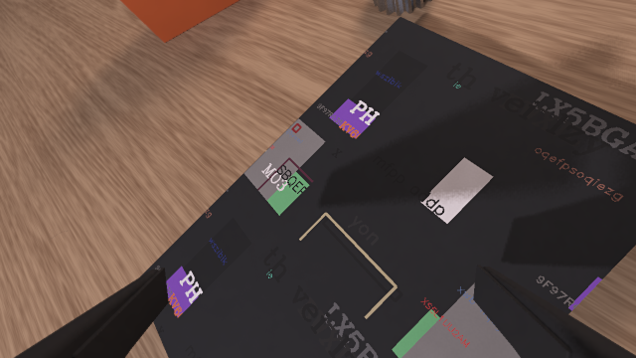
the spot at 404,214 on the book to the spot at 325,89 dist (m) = 0.113
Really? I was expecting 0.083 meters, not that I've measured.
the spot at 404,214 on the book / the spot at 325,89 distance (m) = 0.113
